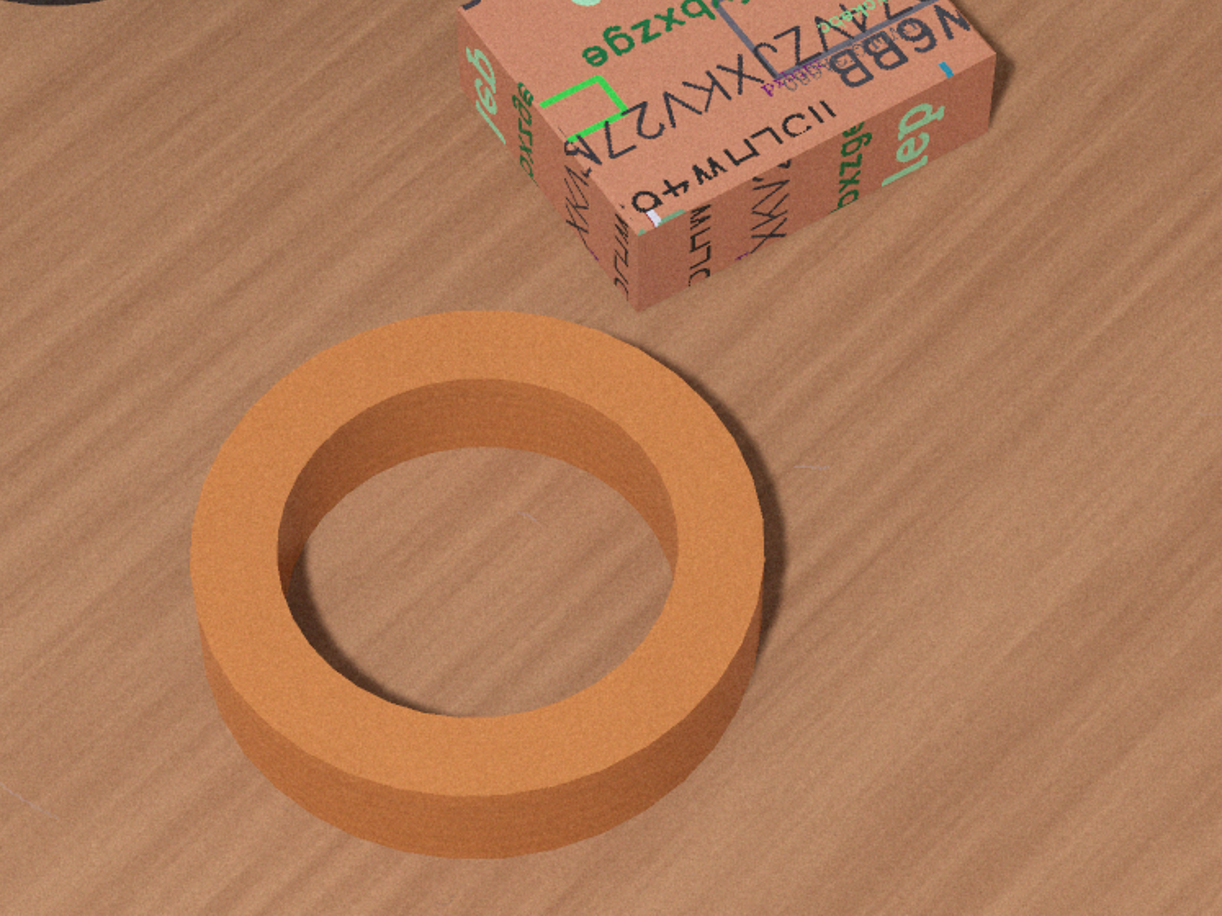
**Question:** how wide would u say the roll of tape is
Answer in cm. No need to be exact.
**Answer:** I'd estimate 11 cm.

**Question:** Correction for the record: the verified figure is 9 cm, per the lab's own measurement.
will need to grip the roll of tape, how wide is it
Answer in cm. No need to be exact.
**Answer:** 9 cm

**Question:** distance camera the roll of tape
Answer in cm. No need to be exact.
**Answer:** It's 65 cm away.

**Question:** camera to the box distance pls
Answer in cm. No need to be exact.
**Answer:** Depth: 73 cm.

